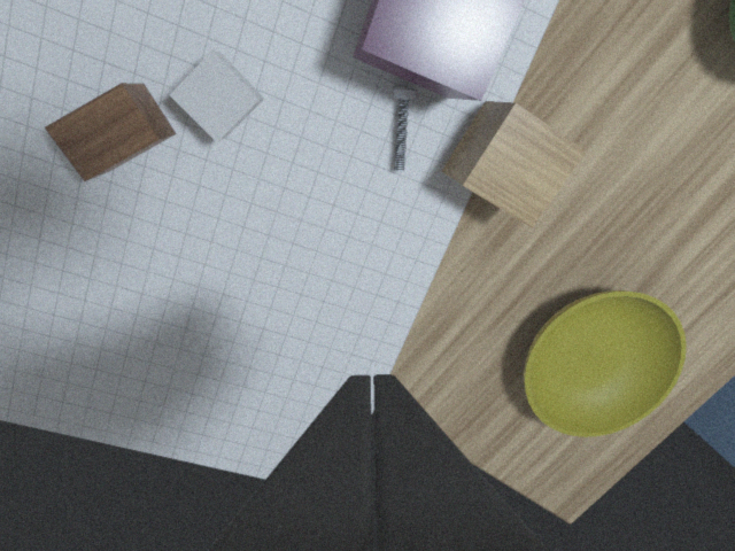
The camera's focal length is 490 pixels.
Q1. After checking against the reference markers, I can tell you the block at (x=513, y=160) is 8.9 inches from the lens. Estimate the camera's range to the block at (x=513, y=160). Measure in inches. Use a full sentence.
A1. Along the camera's viewing axis, the block at (x=513, y=160) is 8.9 inches out.

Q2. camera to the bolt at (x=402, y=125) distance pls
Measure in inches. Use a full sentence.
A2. The bolt at (x=402, y=125) is at a depth of 9.8 inches.

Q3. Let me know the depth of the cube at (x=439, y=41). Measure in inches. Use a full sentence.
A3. The cube at (x=439, y=41) is at a depth of 7.7 inches.

